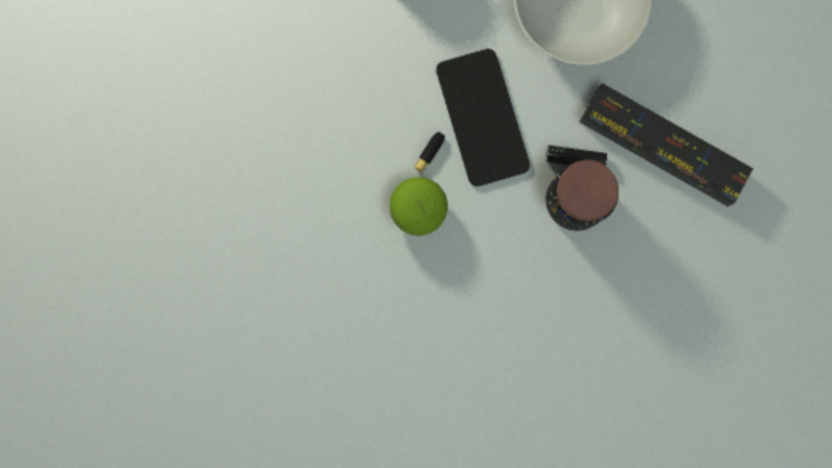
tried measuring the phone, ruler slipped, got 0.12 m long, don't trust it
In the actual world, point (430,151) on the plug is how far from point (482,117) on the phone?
approximately 0.08 m
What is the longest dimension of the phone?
approximately 0.15 m
